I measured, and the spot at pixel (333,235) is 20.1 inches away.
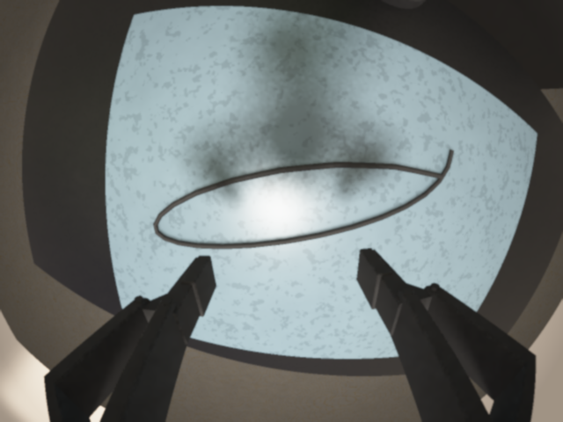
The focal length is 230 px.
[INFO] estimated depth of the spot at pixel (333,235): 20.1 inches.
